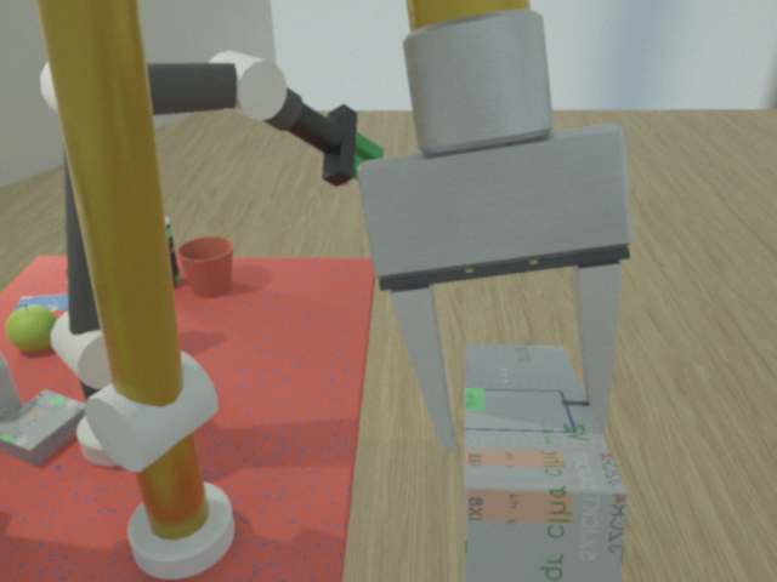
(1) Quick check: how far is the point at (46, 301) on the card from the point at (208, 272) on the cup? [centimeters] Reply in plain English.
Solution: Around 28.6 centimeters, point to point.
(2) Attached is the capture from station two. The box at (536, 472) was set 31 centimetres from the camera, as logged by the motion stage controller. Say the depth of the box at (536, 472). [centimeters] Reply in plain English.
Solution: The depth is 31 centimeters.
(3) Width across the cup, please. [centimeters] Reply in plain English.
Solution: 7.5 centimeters wide.
